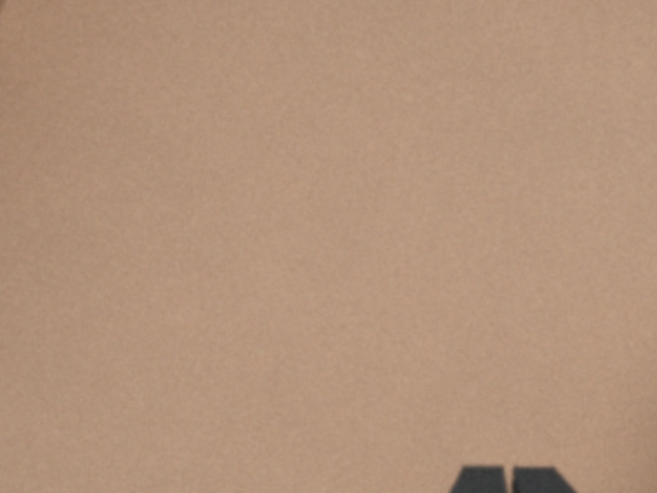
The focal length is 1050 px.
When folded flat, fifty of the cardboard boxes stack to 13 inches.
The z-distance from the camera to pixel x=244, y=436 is 10.5 inches.
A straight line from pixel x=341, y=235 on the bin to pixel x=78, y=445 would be 3.3 inches long.
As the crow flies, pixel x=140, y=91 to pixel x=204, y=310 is 2.2 inches.
